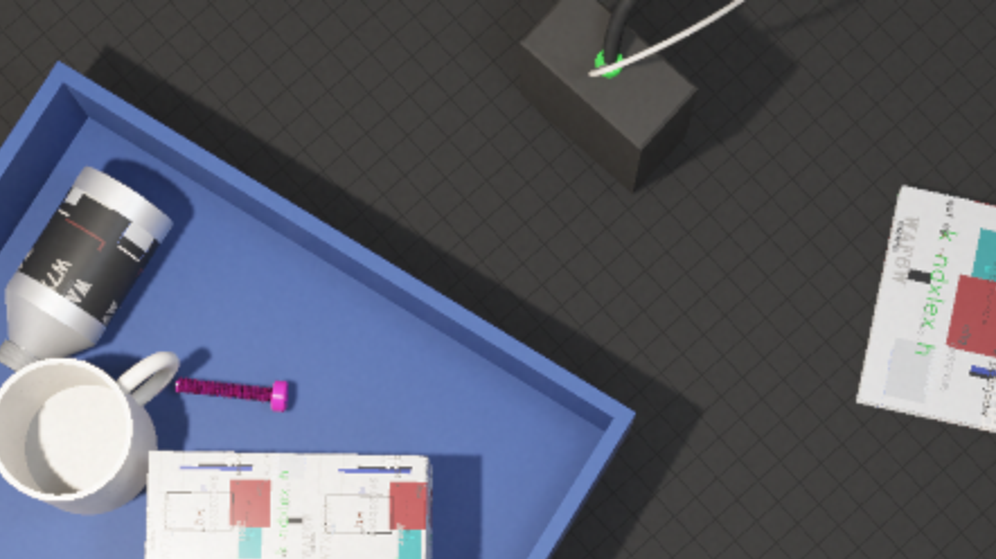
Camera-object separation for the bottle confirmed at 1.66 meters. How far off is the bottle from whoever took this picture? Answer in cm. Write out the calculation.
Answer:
Distance from the camera = 166.0 cm (from the question)
There's nothing to calculate: the depth is 166.0 cm.
